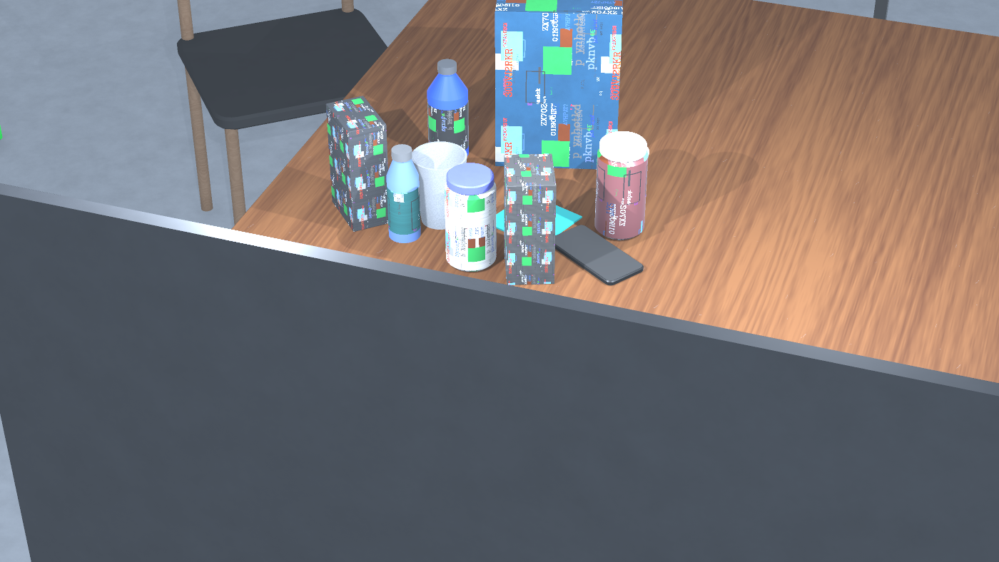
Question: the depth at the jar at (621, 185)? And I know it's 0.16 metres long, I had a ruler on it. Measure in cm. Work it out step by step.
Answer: Physical size: about 16.0 cm (as stated)
Edge pixels: (619, 239), (623, 131)
Size in pixels = sqrt((623 - 619)^2 + (239 - 131)^2) = 108 px
Focal length: about 1770 px
Depth = focal length * physical size / size in pixels = 1770 * 16.0 / 108 = 262.2 cm
